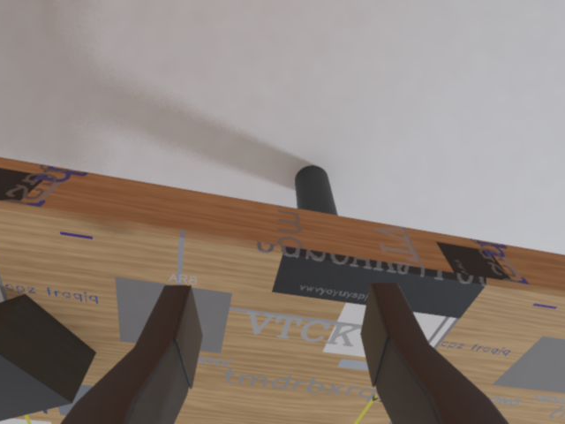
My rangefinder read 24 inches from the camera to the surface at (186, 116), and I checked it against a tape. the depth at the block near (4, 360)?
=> roughly 3.6 inches
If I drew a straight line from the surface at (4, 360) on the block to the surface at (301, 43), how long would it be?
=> roughly 22 inches
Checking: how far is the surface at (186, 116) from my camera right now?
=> 24 inches
